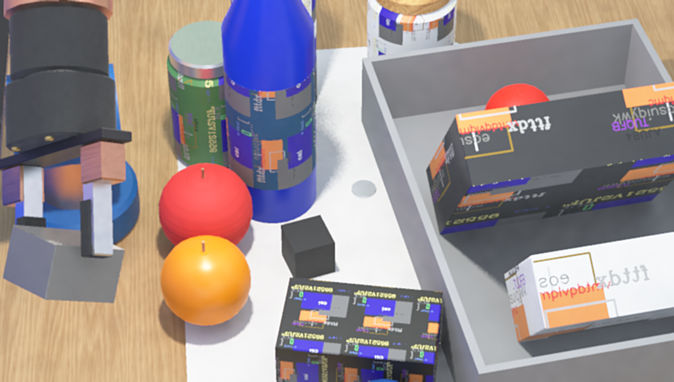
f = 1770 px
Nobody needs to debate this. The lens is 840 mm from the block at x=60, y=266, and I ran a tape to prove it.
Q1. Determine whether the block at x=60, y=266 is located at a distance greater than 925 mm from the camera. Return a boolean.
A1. False

